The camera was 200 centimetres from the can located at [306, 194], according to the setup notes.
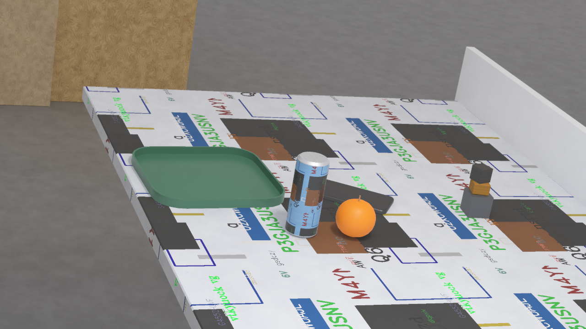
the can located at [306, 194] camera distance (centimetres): 200
